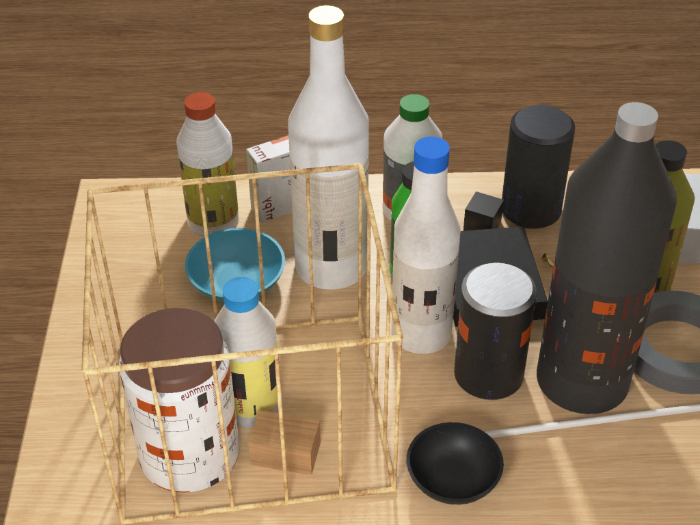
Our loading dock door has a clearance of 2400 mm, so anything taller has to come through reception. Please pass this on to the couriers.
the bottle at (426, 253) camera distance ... 1032 mm
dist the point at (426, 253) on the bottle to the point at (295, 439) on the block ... 200 mm
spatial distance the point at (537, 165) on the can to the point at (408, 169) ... 153 mm
